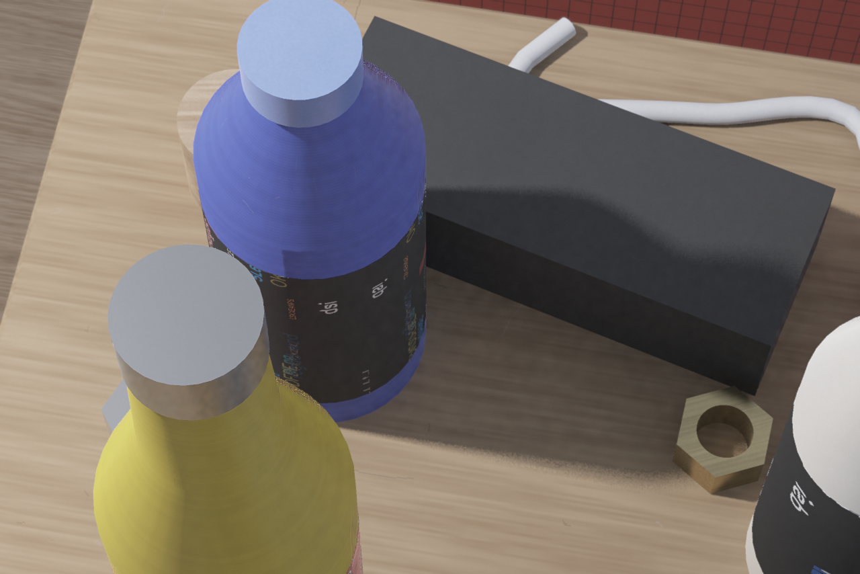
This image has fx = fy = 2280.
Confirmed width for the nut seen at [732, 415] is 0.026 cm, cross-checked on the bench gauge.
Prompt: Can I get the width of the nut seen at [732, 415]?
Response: Roughly 0.026 m. The 0.026 cm figure must have the wrong number or unit.

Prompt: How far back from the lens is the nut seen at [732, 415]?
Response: 0.67 m.

